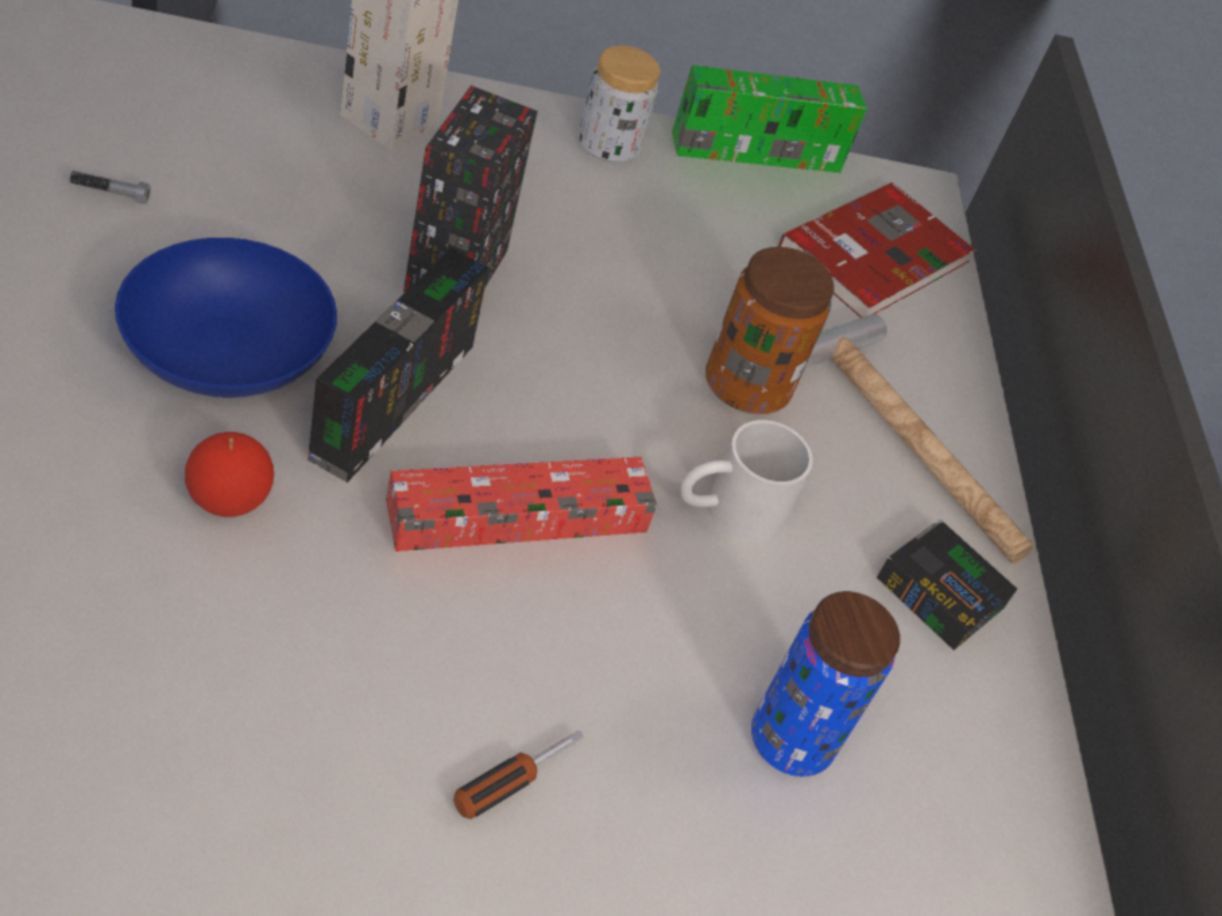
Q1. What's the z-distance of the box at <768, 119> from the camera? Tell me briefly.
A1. The depth is 151.6cm.

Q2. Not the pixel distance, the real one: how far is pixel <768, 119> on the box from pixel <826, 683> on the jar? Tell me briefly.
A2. Around 71.2cm, point to point.

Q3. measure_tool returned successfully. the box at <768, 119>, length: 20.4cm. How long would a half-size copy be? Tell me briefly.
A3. It works out to 10.2cm.

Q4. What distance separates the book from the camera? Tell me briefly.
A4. It's 160.5cm away.

